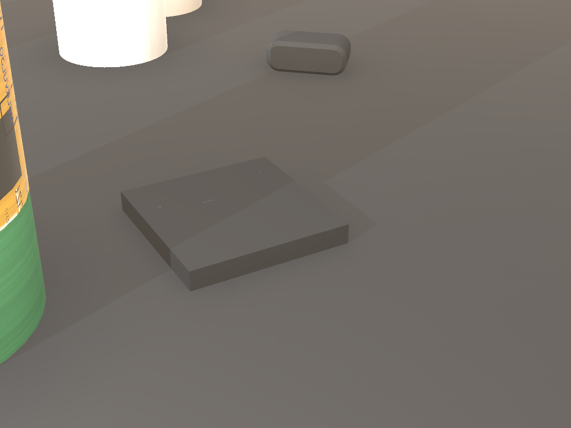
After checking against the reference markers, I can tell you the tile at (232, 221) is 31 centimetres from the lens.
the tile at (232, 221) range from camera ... 31 centimetres
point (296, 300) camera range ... 28 centimetres
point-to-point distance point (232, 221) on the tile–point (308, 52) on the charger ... 17 centimetres
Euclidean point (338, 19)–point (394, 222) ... 25 centimetres
